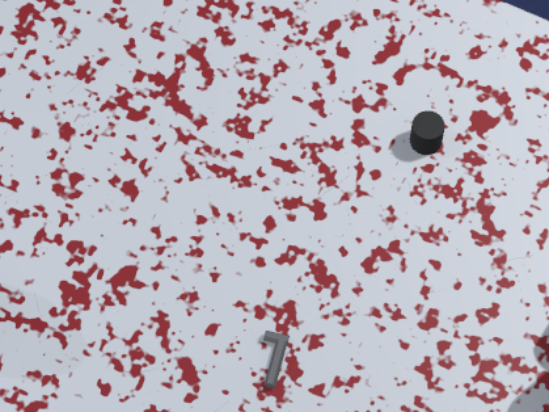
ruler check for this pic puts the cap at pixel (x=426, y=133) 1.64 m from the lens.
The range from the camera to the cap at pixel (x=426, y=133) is 1.64 m.
